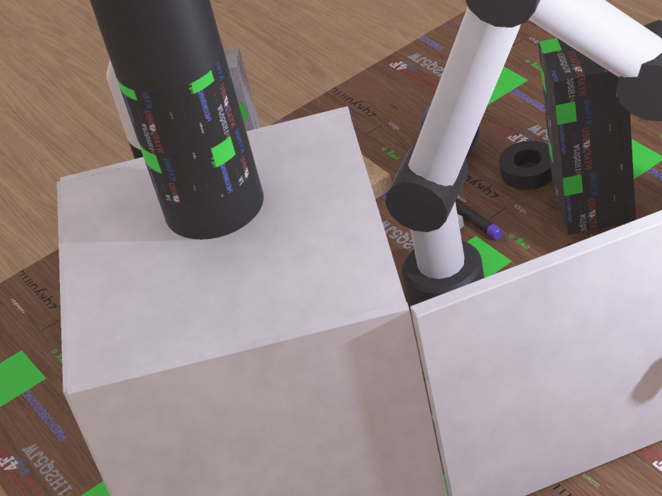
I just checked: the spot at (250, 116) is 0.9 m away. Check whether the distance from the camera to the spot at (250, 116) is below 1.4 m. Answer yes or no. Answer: Yes.
